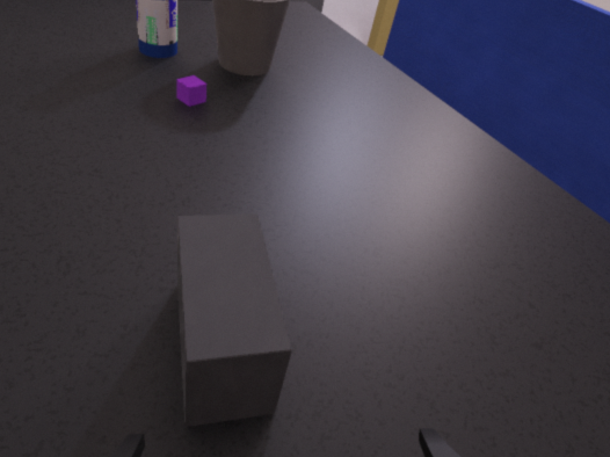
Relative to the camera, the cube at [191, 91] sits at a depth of 45 cm.
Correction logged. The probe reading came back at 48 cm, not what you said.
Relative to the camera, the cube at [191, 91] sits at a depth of 48 cm.
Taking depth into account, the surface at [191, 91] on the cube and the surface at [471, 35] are 57 cm apart.
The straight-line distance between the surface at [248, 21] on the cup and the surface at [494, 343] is 41 cm.
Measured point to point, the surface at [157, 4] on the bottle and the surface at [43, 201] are 29 cm apart.
